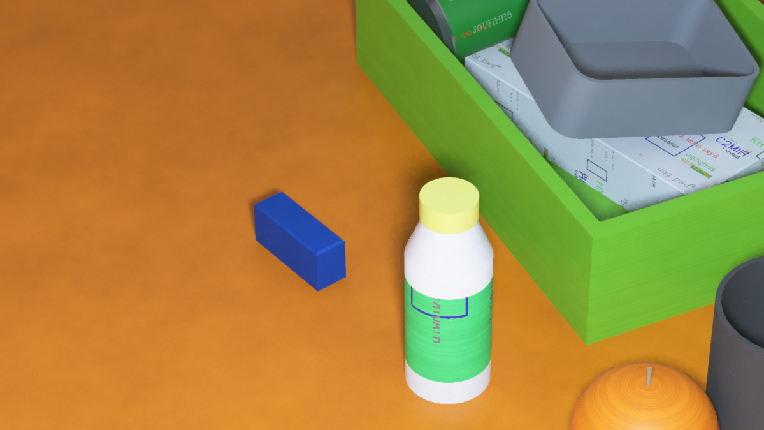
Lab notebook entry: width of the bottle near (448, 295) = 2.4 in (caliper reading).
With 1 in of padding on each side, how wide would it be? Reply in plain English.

It works out to 4.4 in.

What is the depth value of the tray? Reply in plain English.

It's 72.9 in away.

